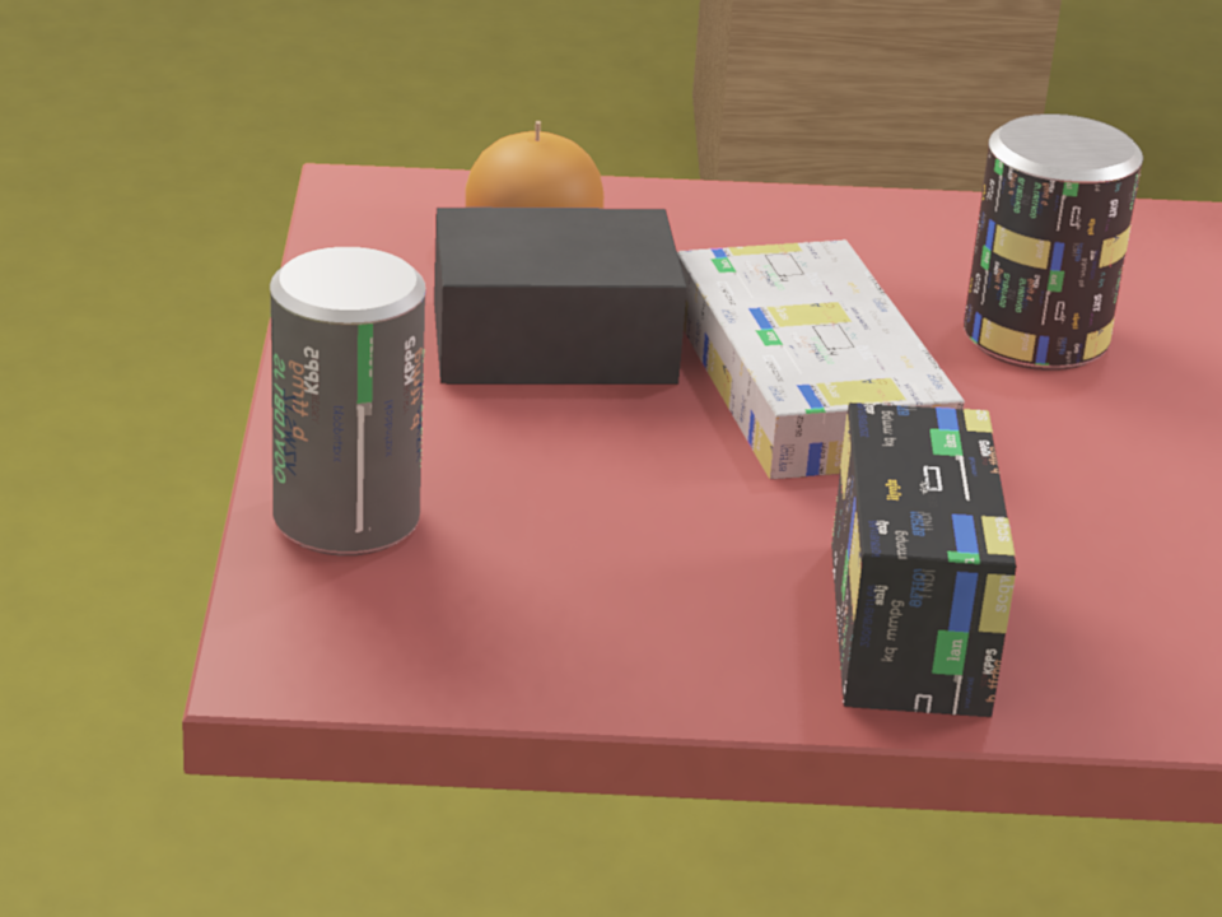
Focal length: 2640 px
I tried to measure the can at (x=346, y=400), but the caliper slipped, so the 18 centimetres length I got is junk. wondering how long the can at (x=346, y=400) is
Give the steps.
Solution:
Distance from the camera: about 114.2 cm
Opposite edges: (348, 247), (348, 555)
Size in pixels = 555 - 247 = 308 px
Actual size = distance from the camera * size in pixels / focal length = 114.2 * 308 / 2640 = 13.3 cm
